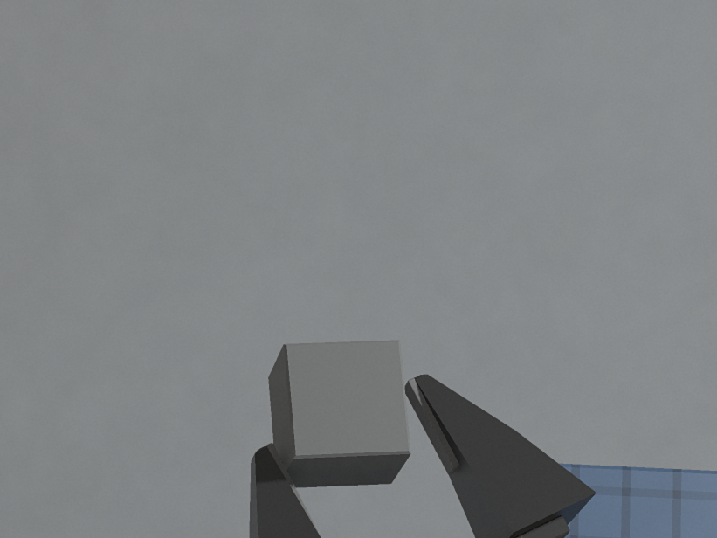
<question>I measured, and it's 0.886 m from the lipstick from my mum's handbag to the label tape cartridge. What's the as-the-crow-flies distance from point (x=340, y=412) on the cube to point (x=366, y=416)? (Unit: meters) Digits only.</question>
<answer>0.008</answer>
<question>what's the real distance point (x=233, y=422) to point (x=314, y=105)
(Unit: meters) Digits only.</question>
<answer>0.239</answer>
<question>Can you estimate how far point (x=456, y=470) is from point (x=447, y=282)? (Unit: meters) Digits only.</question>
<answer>1.214</answer>
